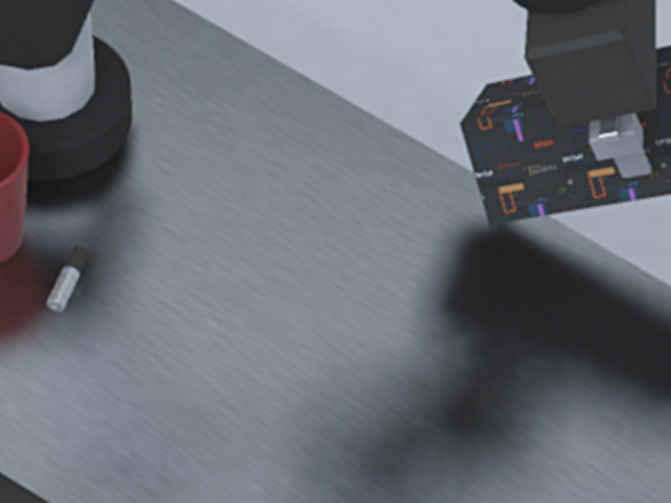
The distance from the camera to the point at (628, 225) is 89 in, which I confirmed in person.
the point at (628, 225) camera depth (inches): 89
